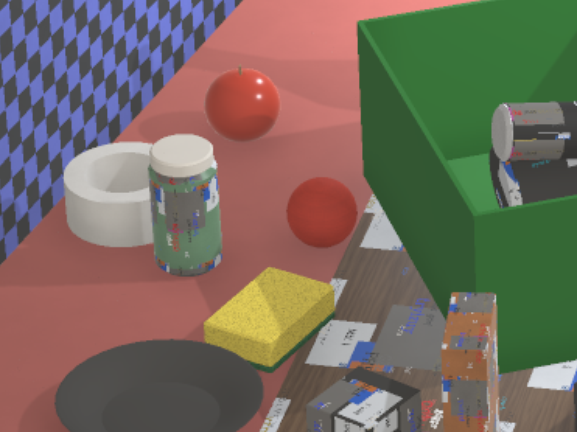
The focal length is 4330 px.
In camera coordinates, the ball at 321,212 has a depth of 4.04 meters.
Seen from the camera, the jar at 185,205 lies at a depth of 4.01 meters.
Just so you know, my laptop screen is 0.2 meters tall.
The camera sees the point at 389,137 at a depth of 4.06 meters.
